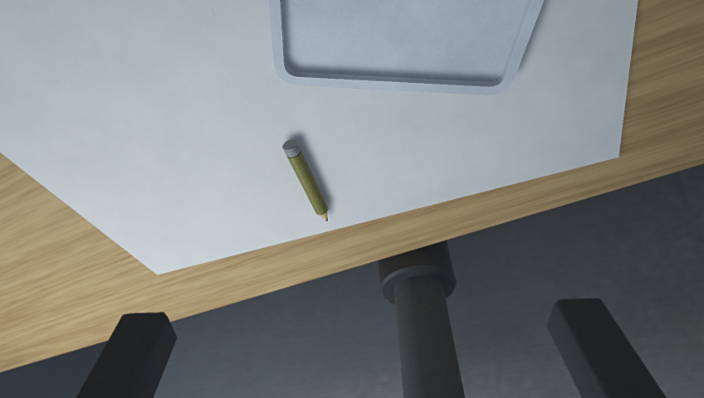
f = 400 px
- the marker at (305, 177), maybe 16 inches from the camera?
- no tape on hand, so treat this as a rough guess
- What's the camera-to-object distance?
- 14 inches
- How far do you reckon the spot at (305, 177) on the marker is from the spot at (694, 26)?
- 12 inches
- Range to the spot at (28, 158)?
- 13.9 inches
